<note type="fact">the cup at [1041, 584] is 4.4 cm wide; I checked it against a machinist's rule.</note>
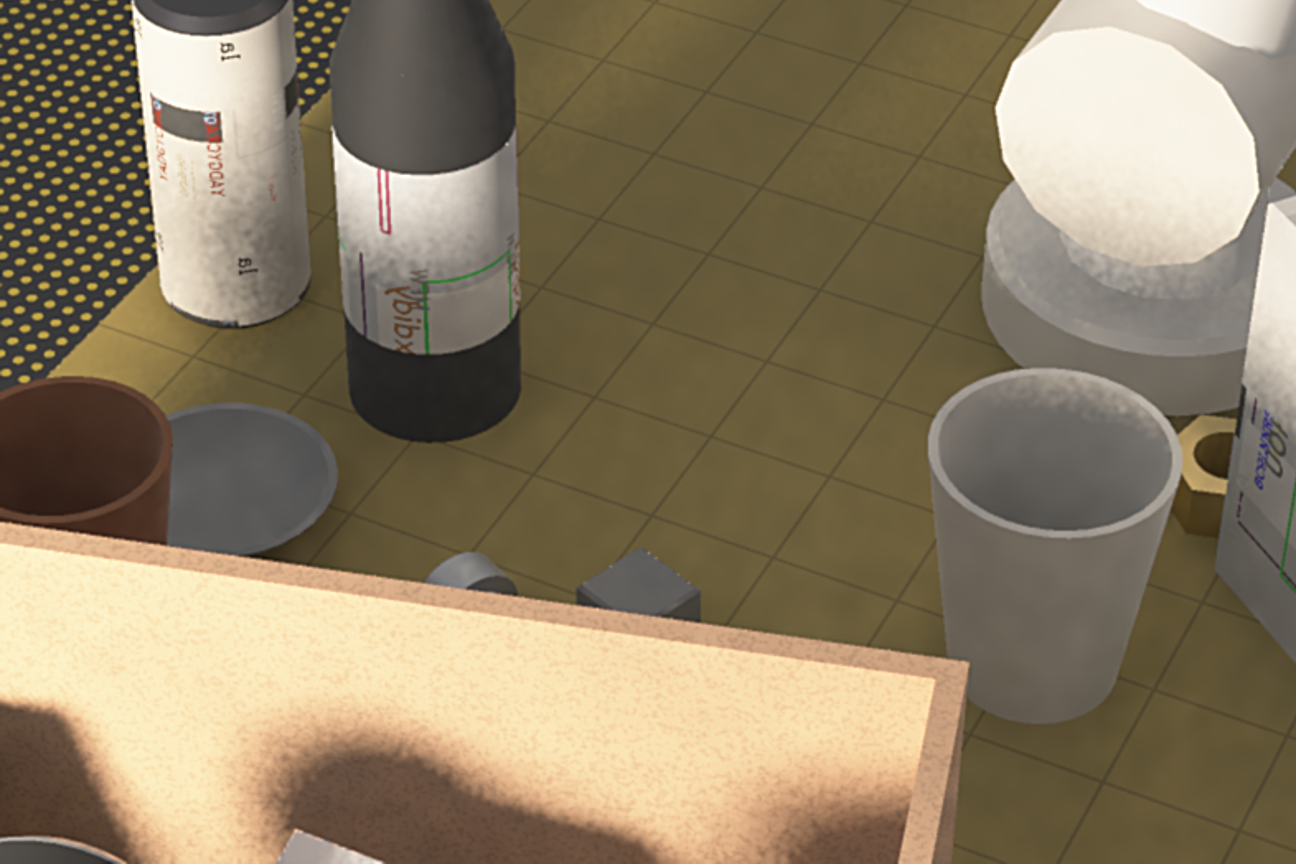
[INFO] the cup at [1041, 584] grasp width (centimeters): 4.4
